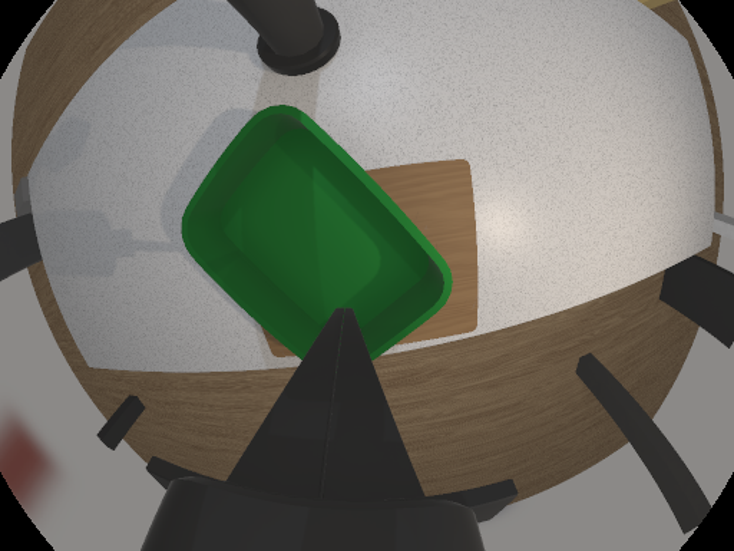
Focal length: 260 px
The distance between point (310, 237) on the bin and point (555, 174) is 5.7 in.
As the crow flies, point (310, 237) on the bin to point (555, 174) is 5.7 in.
